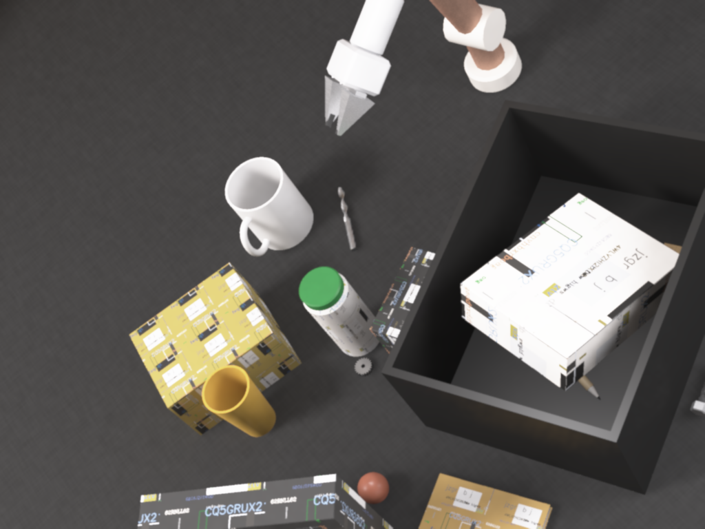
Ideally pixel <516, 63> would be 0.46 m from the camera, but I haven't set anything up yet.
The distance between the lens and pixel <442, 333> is 1.71 m.
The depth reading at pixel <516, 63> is 1.95 m.
